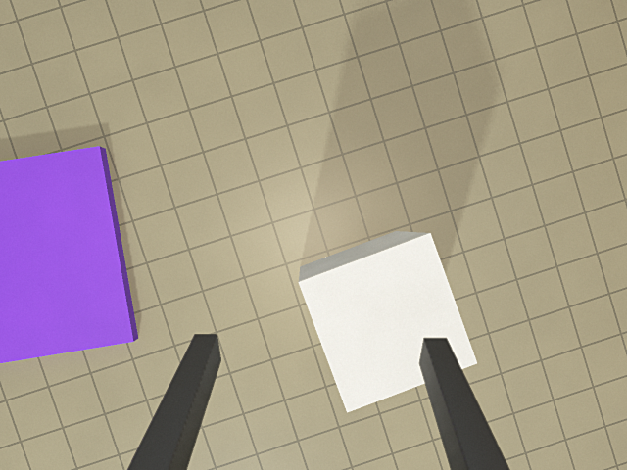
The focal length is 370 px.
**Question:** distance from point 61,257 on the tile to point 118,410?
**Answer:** 83 mm.

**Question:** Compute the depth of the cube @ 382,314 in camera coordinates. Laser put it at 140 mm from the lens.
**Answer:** 140 mm.

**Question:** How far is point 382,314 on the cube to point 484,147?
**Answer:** 111 mm.

